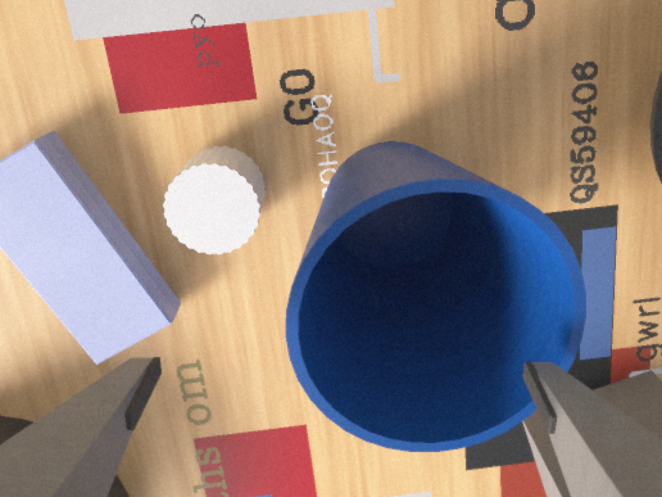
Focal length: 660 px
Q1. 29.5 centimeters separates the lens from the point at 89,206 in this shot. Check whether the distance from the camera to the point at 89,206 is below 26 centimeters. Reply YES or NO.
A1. NO

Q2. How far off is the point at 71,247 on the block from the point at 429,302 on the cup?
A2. approx. 16 centimeters

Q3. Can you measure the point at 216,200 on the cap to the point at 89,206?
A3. approx. 6 centimeters

